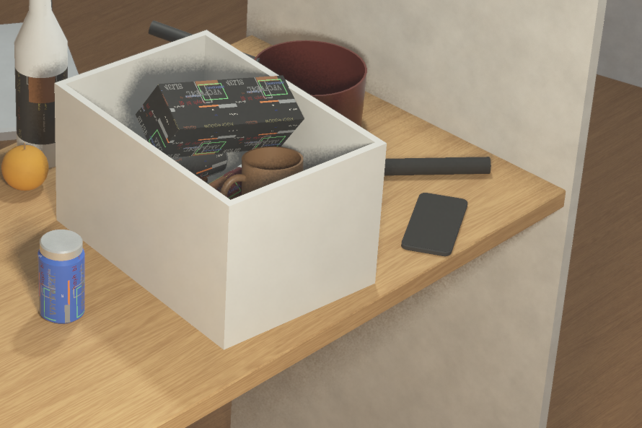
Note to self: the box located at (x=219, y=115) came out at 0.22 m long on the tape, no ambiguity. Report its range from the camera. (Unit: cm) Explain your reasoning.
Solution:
Real span ≈ 22.0 cm (your figure)
Opposite edges: (139, 122), (300, 110)
Apparent span = √((300 - 139)² + (122 - 110)²) = 161 px
Focal length ≈ 2240 px
Depth = focal length × real span / apparent span = 2240 × 22.0 / 161 = 306.1 cm
